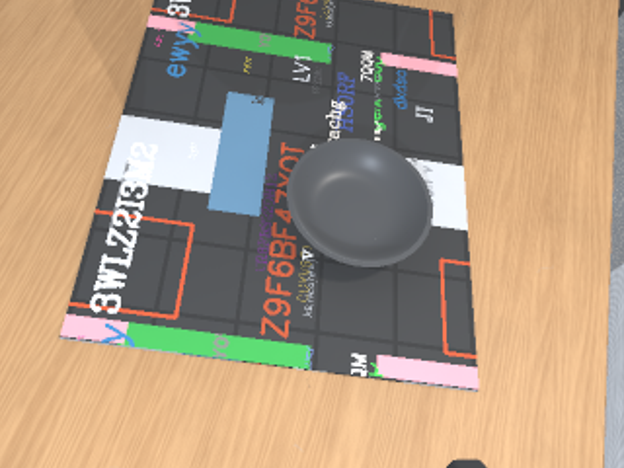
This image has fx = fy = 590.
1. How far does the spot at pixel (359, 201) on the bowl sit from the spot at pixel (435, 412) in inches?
Approx. 5 in.
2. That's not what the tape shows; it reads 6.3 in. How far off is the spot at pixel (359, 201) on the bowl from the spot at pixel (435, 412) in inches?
6.3 in.
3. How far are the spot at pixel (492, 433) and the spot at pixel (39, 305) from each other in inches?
Approx. 12.2 in.
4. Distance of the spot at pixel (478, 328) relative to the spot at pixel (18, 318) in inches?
Approx. 12.4 in.
